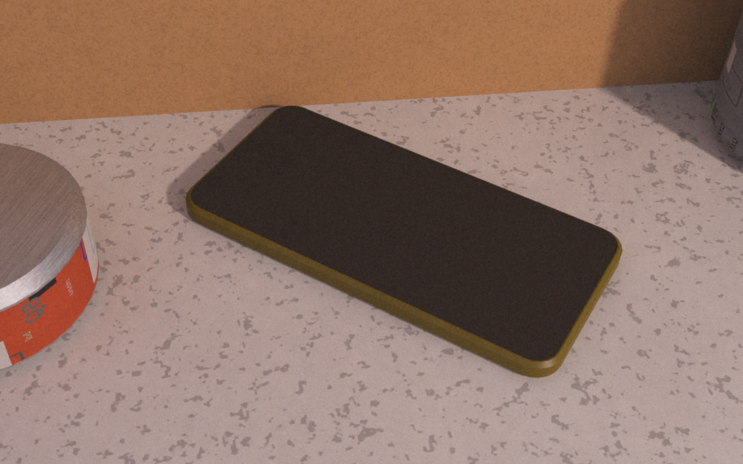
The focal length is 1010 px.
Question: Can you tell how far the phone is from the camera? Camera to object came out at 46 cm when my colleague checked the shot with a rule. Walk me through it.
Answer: Depth ≈ 46.0 cm (as stated)
So the depth is 46.0 cm.
